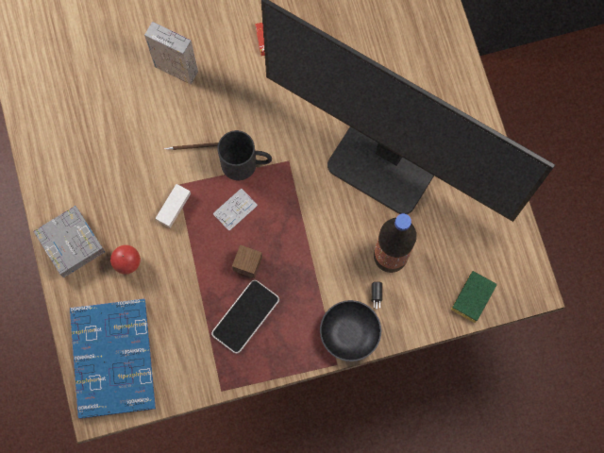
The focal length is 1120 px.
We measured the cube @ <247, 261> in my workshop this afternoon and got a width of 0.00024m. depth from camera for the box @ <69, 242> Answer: 2.43m
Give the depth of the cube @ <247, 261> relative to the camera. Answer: 2.41m
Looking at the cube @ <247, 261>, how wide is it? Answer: I think there's been a mix-up: it looks like 0.05m, not 0.00024m.
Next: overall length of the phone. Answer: 0.15m
